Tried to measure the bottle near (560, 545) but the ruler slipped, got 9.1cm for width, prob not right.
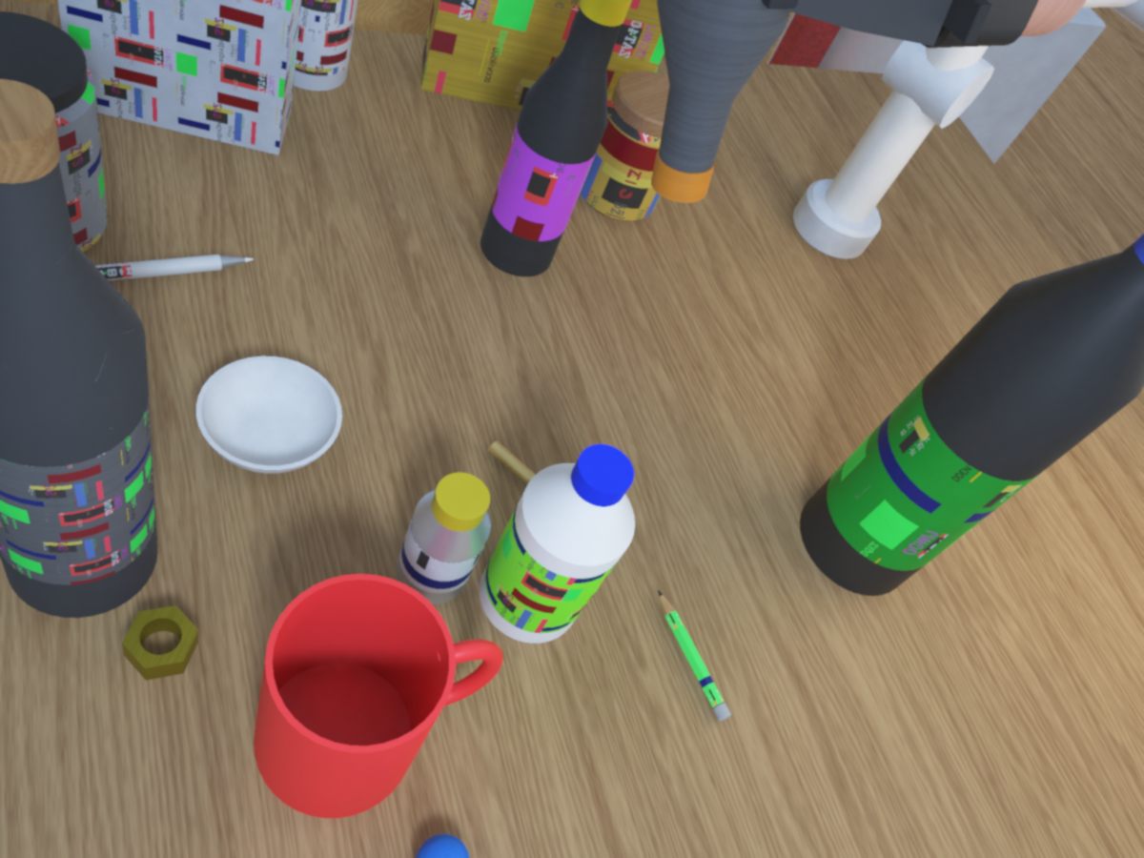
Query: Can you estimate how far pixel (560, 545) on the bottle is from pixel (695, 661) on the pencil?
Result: About 15.5cm.
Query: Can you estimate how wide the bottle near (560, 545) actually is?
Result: It's about 6.1cm across.
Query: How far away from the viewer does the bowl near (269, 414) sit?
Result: Close to 62.2cm.
